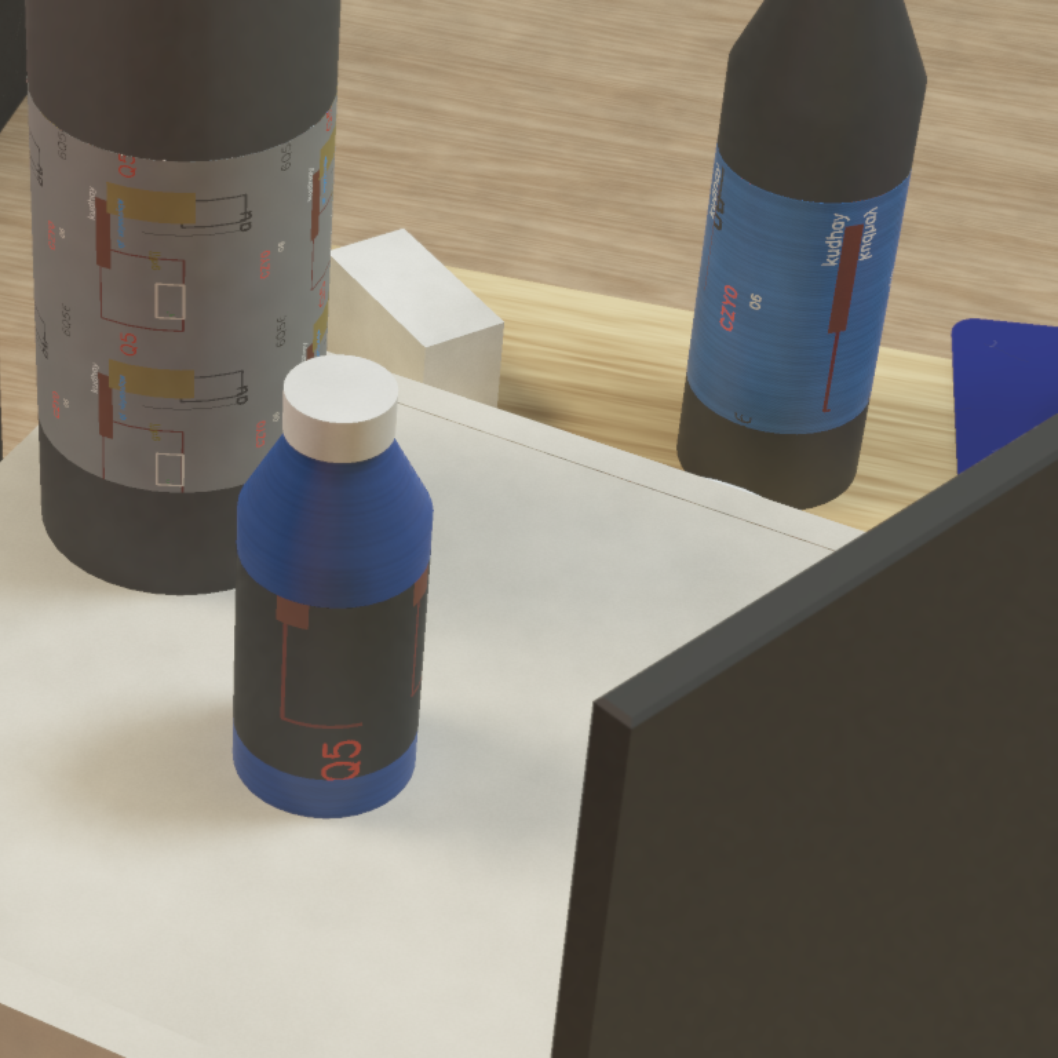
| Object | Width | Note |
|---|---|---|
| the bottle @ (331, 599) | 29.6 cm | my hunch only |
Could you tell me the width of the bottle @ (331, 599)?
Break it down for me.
Distance from the camera ≈ 82.4 cm
Endpoints: (236, 583), (427, 590)
Size in the image = √((427 - 236)² + (590 - 583)²) = 191 px
Focal length ≈ 3060 px
Real size = distance from the camera × size in the image / focal length = 82.4 × 191 / 3060 = 5.1 cm
